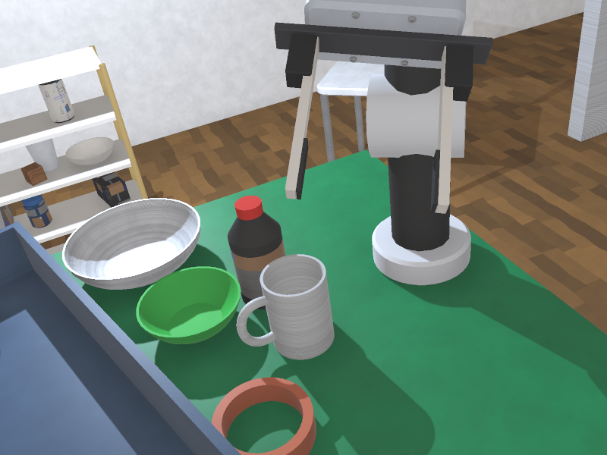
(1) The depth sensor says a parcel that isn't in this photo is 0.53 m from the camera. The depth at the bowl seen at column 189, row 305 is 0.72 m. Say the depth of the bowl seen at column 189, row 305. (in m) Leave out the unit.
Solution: 0.72
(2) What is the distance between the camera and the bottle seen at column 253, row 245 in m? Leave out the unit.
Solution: 0.653
